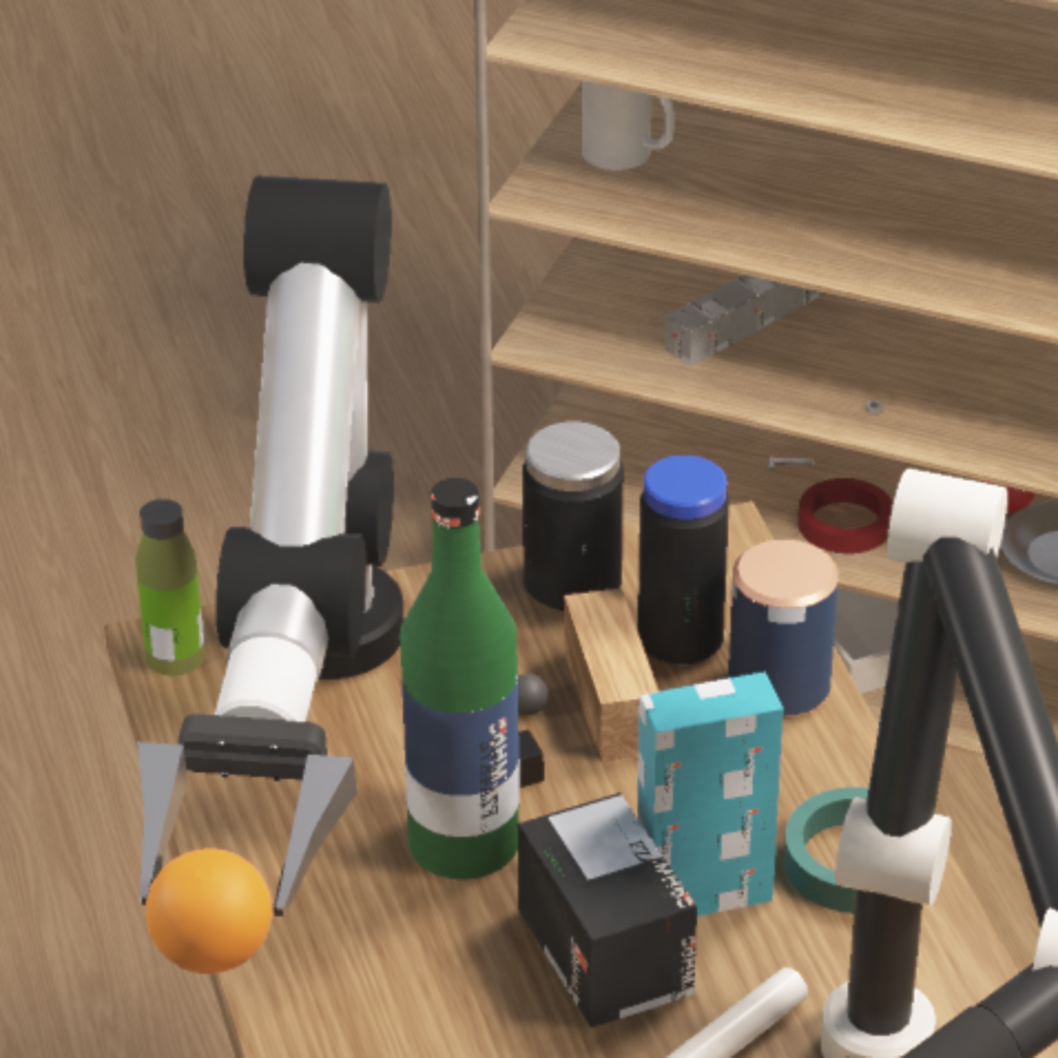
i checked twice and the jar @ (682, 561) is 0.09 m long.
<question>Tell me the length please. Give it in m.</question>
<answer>0.09 m.</answer>
